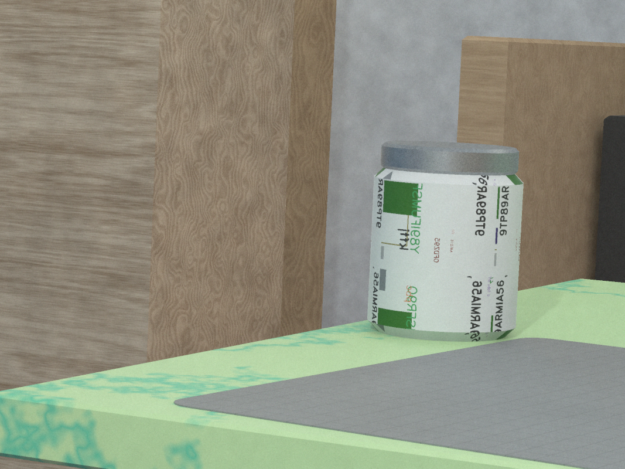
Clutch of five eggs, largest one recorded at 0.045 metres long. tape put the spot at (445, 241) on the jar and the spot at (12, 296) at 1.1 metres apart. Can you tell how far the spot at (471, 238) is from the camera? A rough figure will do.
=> 1.1 metres
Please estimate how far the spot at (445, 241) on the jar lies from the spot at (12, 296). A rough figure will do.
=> 1.1 metres
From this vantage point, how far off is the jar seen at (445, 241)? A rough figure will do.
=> 1.1 metres
